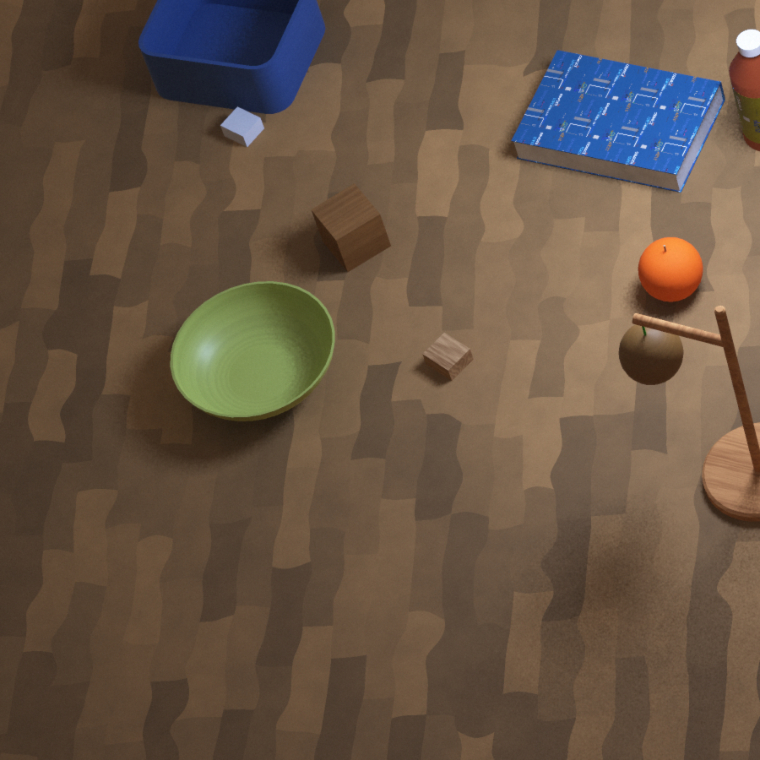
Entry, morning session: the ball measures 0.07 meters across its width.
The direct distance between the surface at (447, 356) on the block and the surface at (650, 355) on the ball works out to 0.39 meters.
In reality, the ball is 0.07 meters wide.
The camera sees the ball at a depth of 4.48 meters.
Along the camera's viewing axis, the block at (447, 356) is 4.8 meters out.
